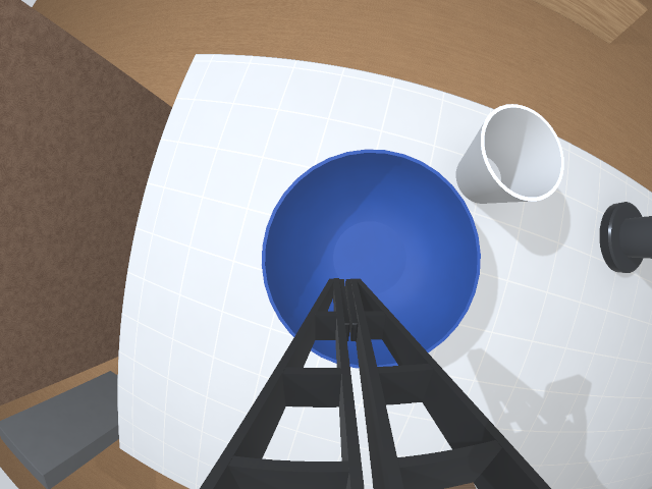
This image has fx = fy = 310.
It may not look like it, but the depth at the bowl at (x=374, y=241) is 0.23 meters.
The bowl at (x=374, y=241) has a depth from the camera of 0.23 meters.
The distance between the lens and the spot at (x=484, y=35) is 0.88 meters.
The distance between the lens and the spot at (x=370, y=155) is 0.19 meters.
